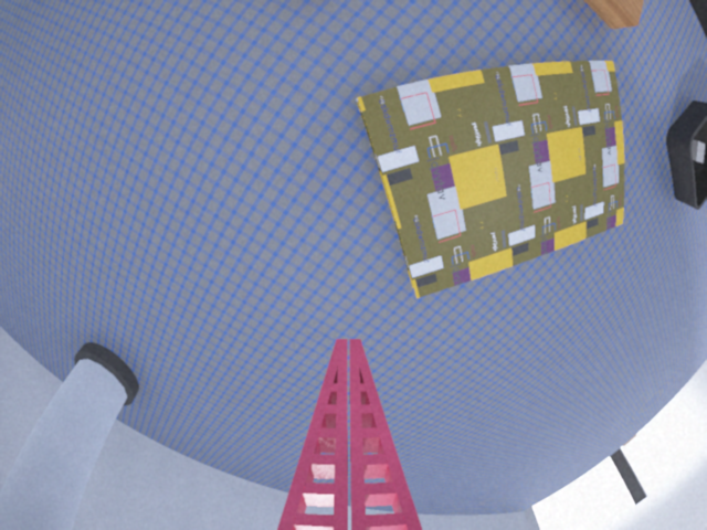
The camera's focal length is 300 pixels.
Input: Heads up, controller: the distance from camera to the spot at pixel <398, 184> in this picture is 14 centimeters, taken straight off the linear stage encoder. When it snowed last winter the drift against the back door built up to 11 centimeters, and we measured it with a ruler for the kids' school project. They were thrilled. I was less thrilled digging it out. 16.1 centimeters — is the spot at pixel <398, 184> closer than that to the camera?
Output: yes
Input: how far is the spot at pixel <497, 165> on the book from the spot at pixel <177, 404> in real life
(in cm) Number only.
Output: 31.2
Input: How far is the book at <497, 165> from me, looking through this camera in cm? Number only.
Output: 13.6
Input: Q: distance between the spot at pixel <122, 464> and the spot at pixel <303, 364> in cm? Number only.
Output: 26.6
